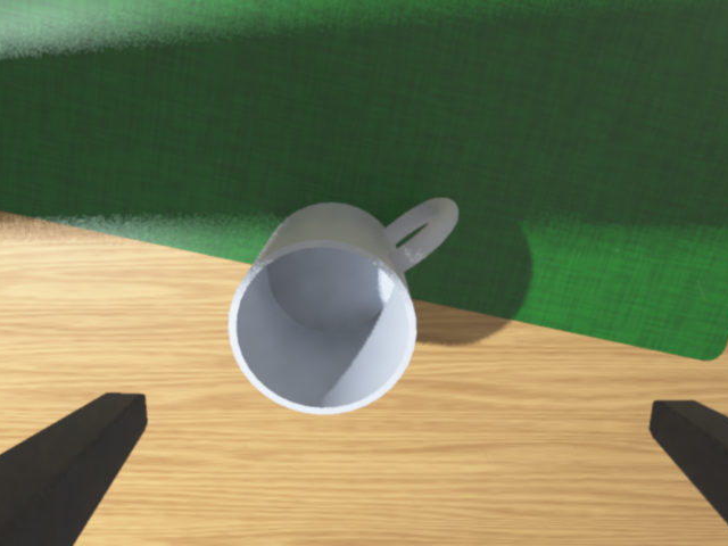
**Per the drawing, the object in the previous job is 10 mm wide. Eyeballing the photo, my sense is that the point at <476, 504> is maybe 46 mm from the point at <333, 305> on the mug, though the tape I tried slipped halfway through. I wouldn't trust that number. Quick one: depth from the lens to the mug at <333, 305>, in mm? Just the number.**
320

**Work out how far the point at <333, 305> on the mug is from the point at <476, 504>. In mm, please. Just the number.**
166

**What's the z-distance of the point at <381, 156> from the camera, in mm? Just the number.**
300

